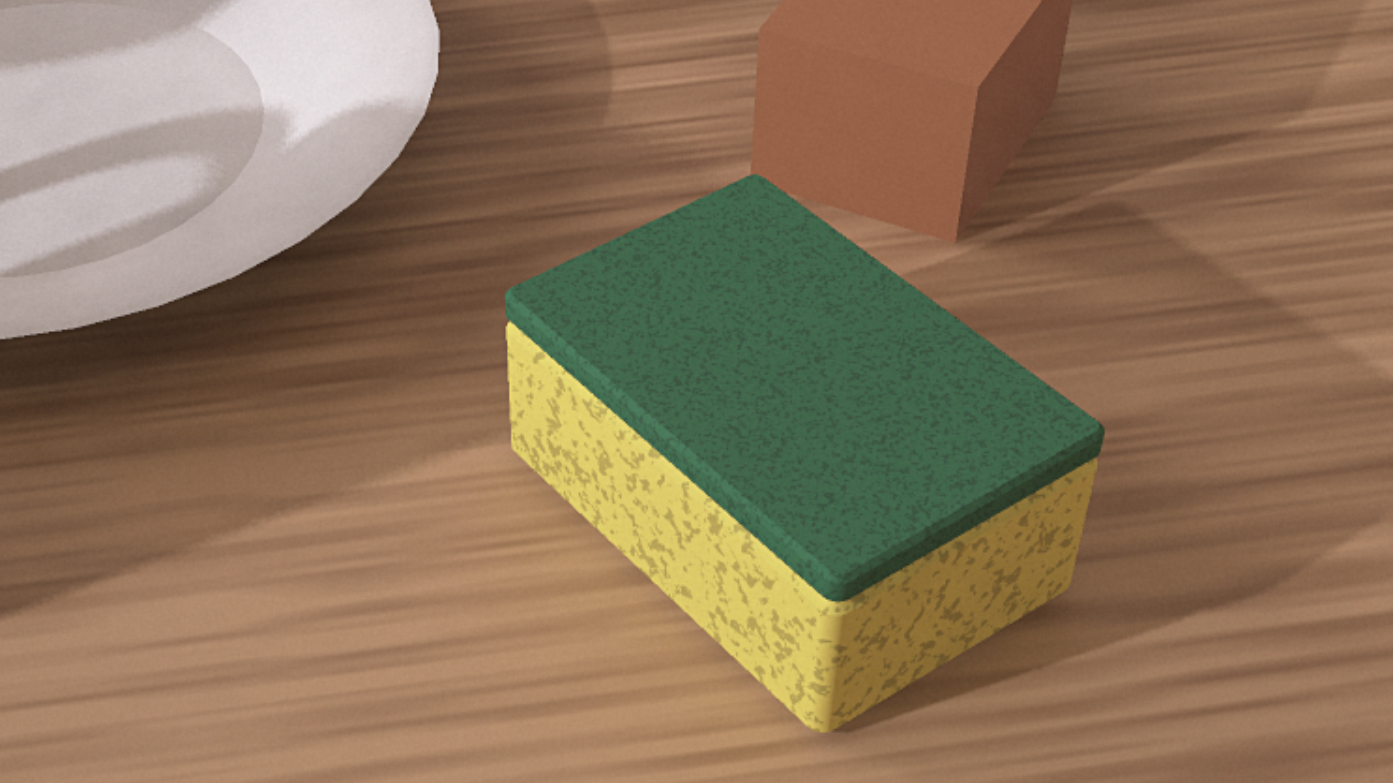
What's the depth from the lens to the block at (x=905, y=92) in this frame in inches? 16.4 inches
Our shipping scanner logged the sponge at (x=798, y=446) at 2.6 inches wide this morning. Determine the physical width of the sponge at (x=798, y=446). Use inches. 2.6 inches
